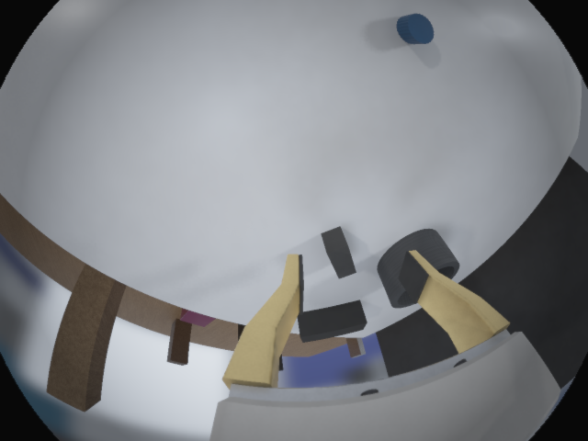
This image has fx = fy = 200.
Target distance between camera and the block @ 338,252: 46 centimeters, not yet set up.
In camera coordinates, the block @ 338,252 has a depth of 15.3 centimeters.
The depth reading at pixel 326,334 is 25.7 centimeters.
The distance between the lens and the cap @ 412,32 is 6 centimeters.
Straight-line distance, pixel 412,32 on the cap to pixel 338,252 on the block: 16 centimeters.
